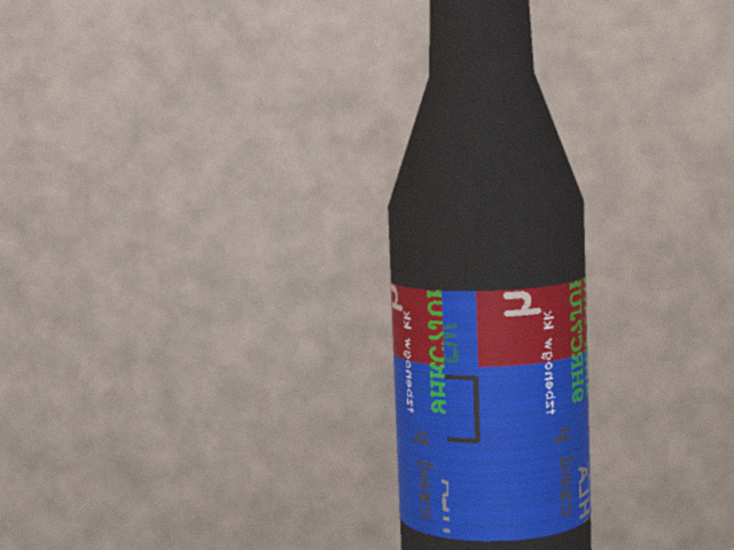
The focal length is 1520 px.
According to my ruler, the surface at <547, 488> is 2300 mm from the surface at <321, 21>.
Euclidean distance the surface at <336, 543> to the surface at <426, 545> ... 2398 mm.
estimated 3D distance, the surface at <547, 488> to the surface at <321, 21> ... 2300 mm.
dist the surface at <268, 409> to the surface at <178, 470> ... 216 mm.
